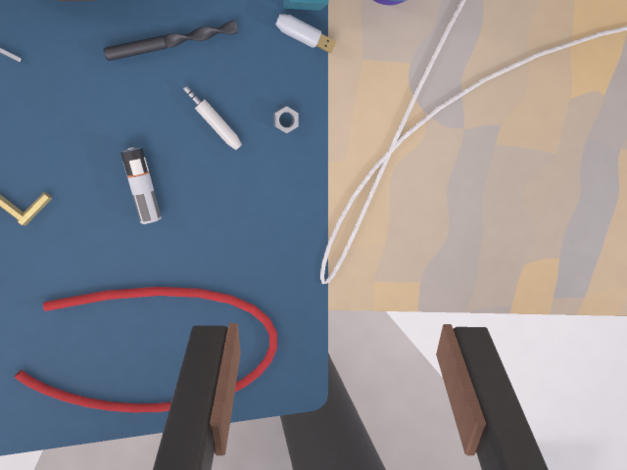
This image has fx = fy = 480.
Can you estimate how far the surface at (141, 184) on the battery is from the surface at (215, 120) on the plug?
65 mm
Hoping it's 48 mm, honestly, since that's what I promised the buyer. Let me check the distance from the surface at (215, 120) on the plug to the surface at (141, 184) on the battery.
65 mm
